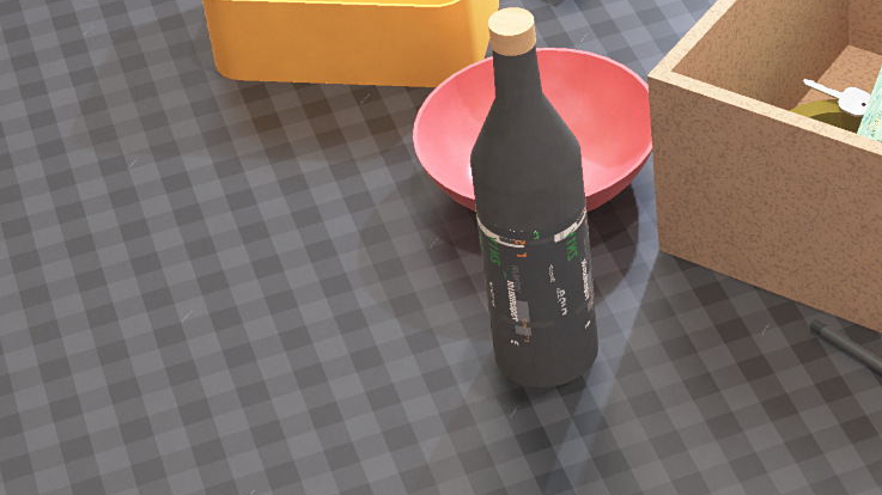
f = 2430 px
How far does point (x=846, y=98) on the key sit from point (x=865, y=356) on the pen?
My estimate is 0.24 metres.

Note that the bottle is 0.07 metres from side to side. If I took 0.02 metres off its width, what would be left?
It works out to 0.05 metres.

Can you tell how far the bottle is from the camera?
The depth is 1.54 metres.

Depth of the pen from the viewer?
It's 1.63 metres away.

